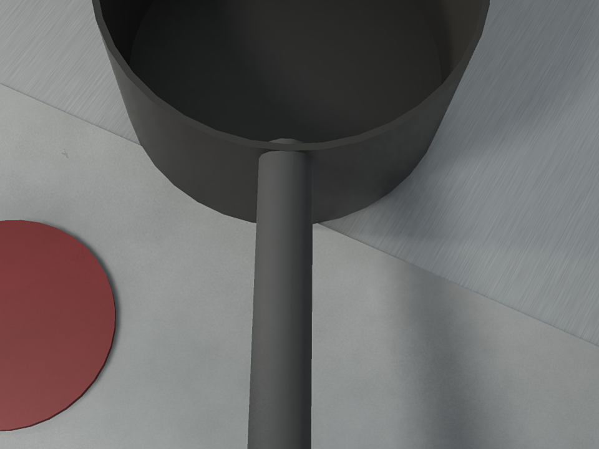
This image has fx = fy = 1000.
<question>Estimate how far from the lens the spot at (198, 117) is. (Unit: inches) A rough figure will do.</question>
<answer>20 inches</answer>
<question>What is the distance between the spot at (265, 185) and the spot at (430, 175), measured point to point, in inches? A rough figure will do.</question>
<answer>5 inches</answer>
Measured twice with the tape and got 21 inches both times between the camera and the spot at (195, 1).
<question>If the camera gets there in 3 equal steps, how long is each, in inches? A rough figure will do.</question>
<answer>7 inches</answer>
